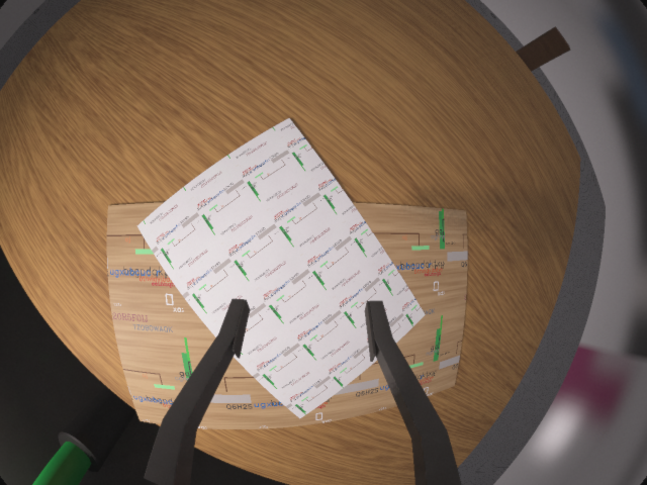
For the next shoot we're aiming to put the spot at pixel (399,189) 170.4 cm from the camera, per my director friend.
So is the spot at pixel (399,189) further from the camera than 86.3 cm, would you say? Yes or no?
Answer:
no
